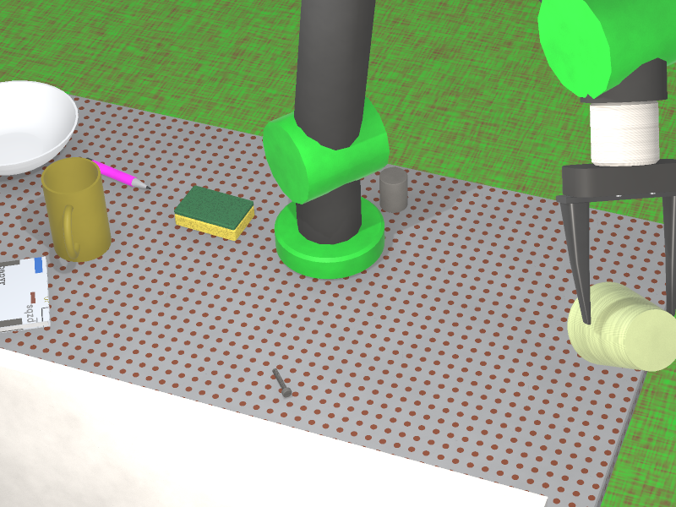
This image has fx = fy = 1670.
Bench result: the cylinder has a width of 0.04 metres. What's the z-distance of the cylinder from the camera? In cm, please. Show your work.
True size = 4.0 cm (from the question)
Edge pixels: (379, 190), (406, 190)
Apparent size = 406 - 379 = 27 px
Distance = focal length * true size / apparent size = 1670 * 4.0 / 27 = 247.4 cm
